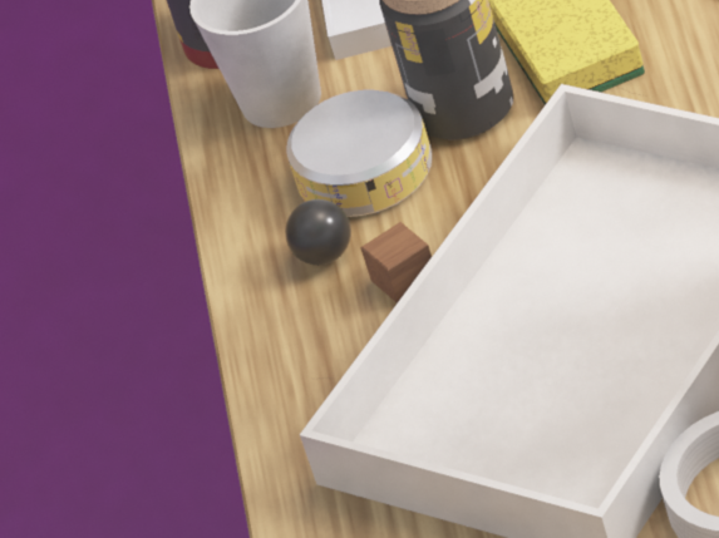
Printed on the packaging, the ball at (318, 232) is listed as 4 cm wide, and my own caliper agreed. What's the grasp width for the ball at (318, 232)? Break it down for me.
Real size: about 4.0 cm, as given
So the width is 4.0 cm.
